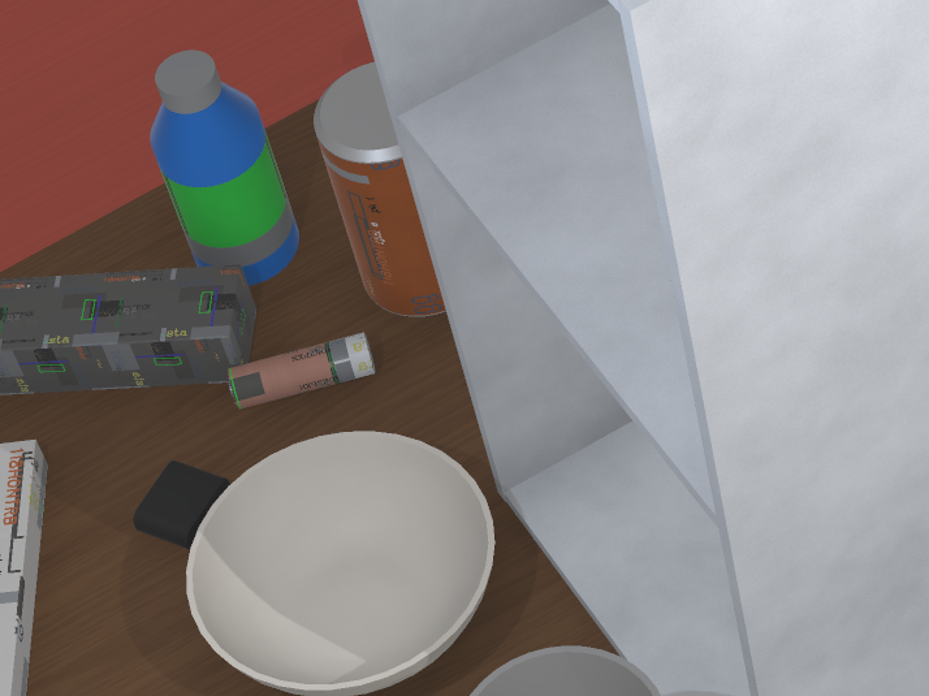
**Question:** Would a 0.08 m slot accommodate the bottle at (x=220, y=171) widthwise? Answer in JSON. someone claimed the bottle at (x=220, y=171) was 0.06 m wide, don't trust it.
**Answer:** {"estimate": true}

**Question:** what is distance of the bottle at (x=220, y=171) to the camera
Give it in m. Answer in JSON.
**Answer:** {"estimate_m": 1.48}

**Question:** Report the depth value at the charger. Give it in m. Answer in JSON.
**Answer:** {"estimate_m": 1.45}

